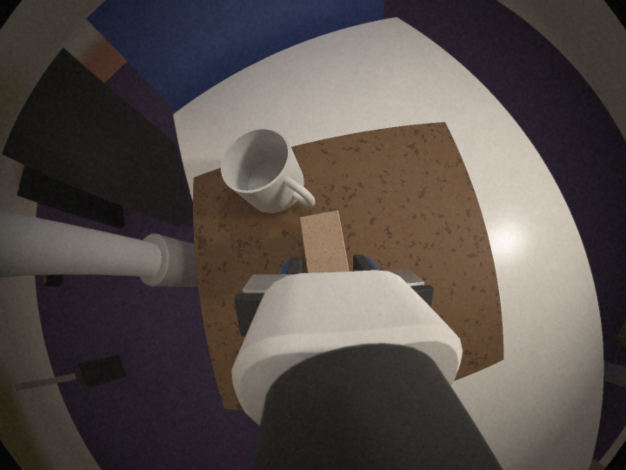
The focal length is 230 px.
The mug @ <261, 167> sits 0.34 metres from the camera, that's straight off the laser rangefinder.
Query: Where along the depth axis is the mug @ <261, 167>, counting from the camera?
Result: 0.34 metres
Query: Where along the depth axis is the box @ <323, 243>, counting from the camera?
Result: ~0.208 metres
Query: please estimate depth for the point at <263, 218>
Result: ~0.328 metres
